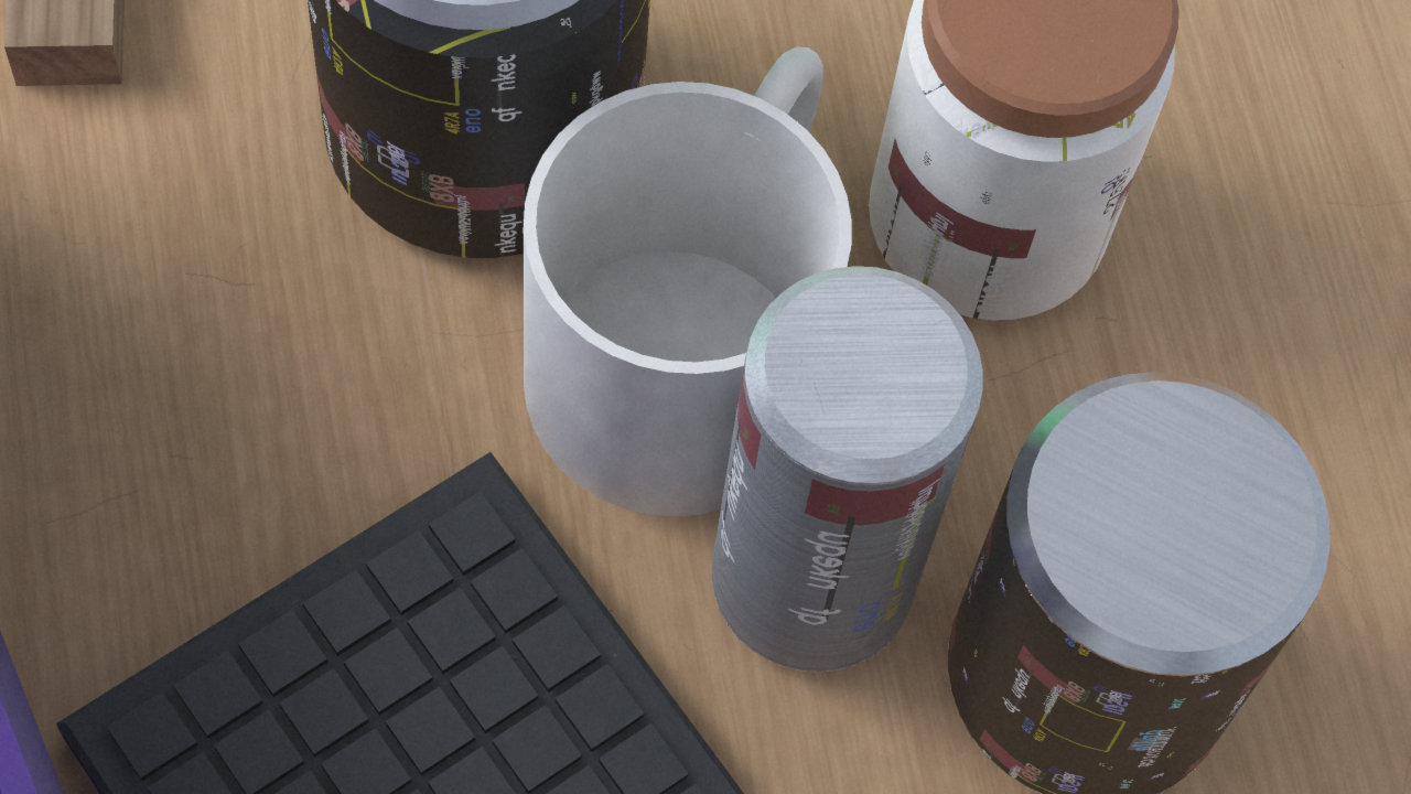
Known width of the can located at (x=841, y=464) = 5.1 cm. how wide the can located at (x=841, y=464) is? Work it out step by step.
Physical size = 5.1 cm (from the question)
Answer: 5.1 cm
